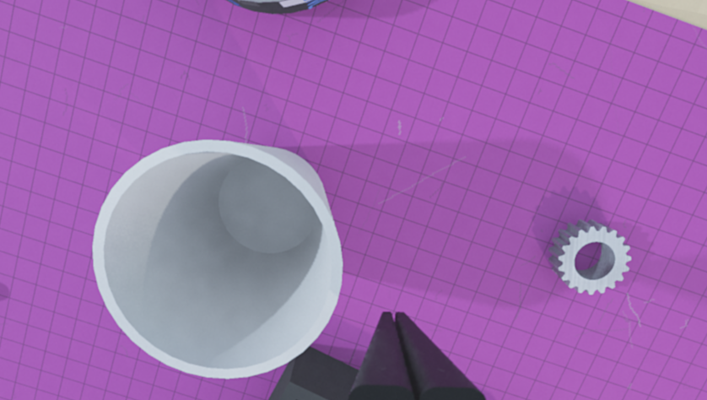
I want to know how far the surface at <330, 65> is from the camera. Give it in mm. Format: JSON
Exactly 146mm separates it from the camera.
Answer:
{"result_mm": 146}
